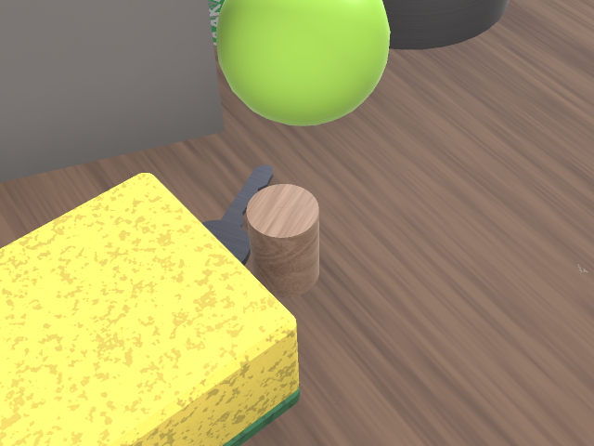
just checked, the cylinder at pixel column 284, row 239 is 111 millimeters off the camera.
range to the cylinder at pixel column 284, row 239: 111 millimeters
